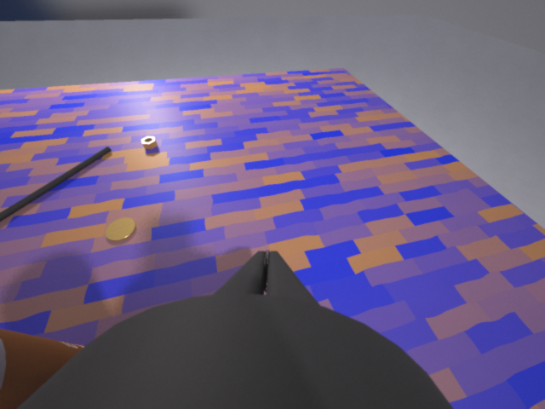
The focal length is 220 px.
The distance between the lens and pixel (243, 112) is 357 mm.
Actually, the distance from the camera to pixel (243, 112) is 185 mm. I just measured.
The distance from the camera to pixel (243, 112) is 185 mm.
